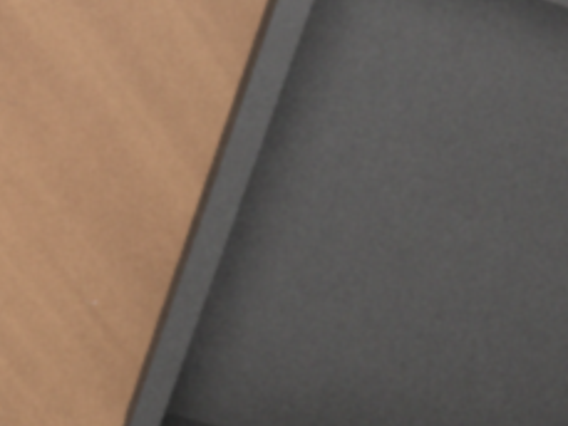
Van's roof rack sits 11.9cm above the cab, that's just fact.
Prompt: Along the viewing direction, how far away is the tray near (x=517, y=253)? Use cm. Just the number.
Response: 21.5

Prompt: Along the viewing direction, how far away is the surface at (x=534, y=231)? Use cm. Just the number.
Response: 21.3

